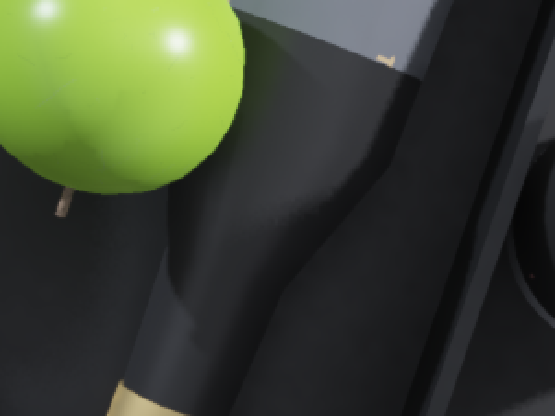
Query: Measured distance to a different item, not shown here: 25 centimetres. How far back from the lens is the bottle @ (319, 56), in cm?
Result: 49.8 centimeters
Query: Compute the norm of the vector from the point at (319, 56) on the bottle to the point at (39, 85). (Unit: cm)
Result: 7.6 centimeters
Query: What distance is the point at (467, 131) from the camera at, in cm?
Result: 55.9 centimeters
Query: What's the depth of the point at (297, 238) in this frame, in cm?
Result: 51.4 centimeters
